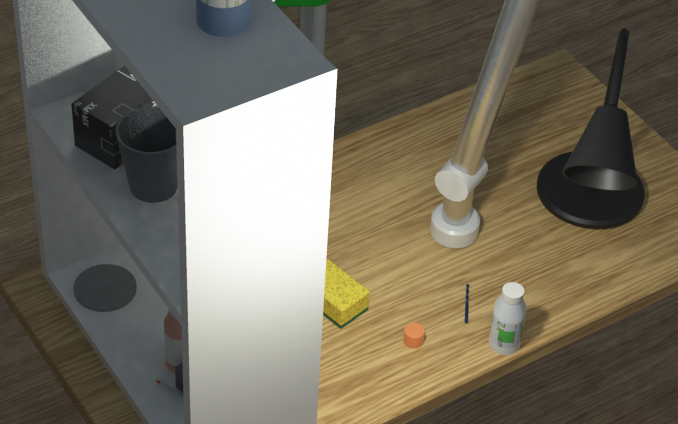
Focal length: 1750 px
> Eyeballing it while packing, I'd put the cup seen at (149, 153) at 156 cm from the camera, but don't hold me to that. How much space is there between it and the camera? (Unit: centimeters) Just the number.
209
